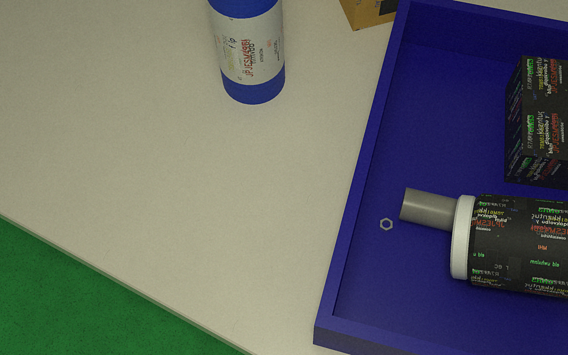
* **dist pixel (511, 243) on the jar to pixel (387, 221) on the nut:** 6 inches
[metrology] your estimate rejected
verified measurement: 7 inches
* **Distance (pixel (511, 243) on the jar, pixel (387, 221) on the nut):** 7 inches
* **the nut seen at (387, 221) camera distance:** 30.6 inches
